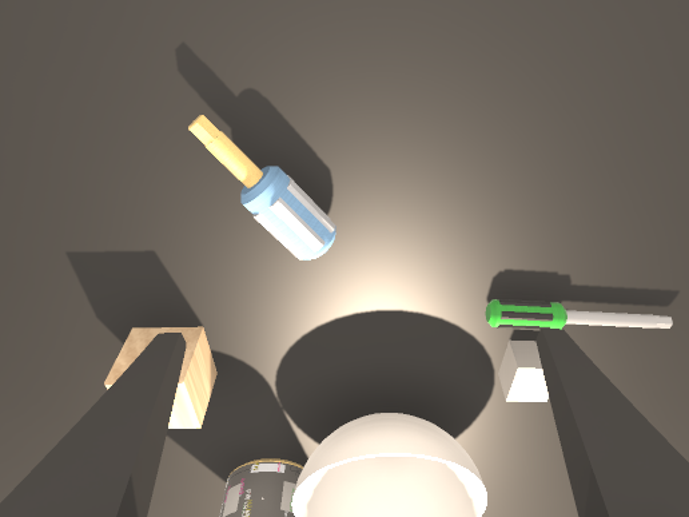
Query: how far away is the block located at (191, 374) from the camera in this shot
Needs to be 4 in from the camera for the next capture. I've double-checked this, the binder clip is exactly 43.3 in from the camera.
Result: About 11.1 in.
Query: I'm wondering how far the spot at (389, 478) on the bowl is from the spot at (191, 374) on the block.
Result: About 7.6 in.
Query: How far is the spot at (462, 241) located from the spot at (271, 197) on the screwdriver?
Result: About 4.1 in.
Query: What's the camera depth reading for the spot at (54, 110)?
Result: About 8.8 in.
